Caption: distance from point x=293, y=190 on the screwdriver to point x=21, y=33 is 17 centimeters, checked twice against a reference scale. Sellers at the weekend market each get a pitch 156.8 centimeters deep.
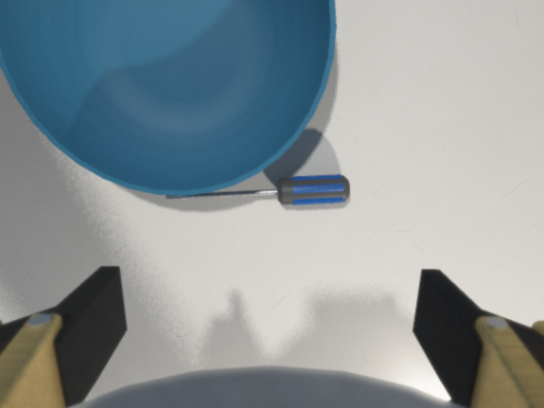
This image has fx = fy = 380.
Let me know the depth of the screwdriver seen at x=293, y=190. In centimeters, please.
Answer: 23.8 centimeters.
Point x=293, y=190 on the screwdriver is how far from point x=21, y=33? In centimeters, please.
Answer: 17 centimeters.
